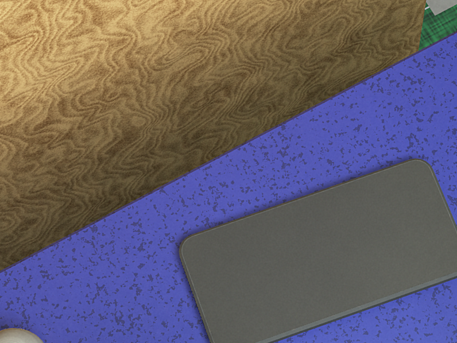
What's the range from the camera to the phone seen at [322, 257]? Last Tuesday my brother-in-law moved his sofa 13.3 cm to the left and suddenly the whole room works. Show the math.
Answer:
Actual size ≈ 7.4 cm
Endpoints: (303, 196), (345, 316)
Apparent size = √((345 − 303)² + (316 − 196)²) = 127 px
Focal length ≈ 1770 px
Depth = focal length × actual size / apparent size = 1770 × 7.4 / 127 = 103.1 cm
